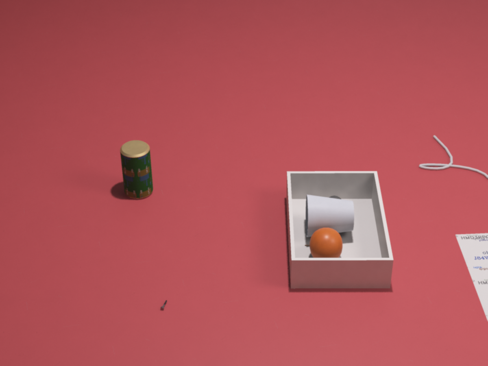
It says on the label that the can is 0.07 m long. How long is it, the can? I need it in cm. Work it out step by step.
True span: about 7.0 cm (your figure)
So the length is 7.0 cm.
